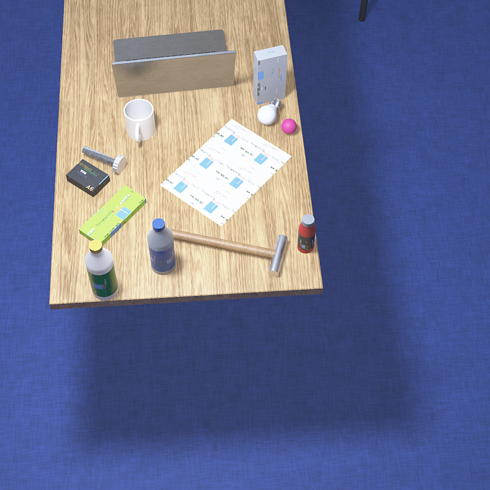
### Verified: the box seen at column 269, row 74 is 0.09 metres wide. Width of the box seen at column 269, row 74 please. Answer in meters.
0.09 metres

